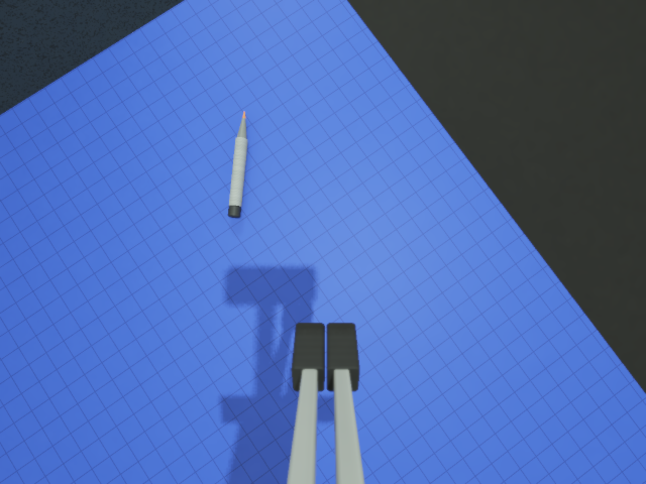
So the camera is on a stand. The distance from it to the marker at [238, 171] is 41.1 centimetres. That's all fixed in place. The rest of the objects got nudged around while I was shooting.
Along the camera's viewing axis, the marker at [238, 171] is 41.1 centimetres out.
